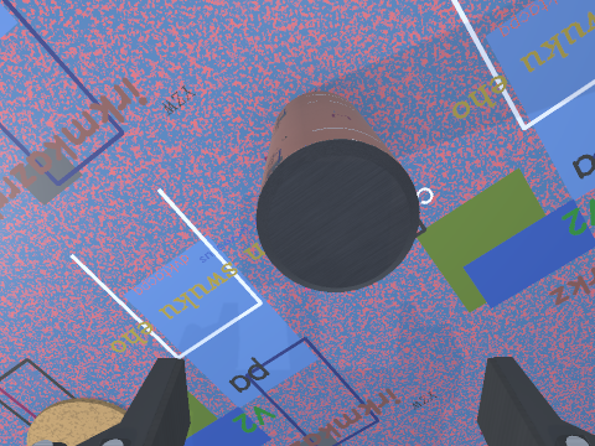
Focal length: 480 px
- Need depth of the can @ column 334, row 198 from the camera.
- 14.7 cm
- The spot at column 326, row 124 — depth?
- 16.8 cm
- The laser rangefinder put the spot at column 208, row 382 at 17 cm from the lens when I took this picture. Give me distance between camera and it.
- 17 cm
